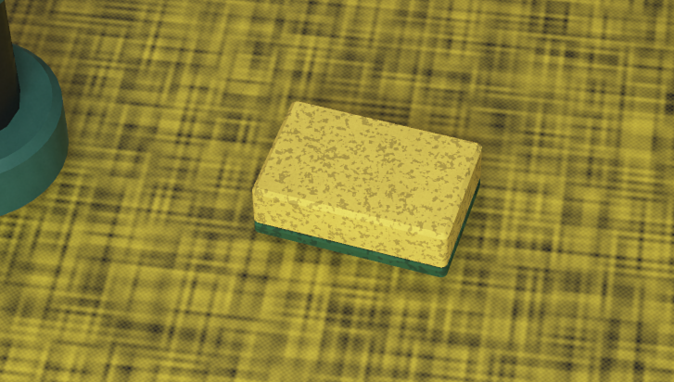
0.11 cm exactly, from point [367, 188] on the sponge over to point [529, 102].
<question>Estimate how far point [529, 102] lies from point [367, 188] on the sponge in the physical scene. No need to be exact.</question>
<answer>It looks closer to 0.11 m, so I'd double-check that 0.11 cm.</answer>
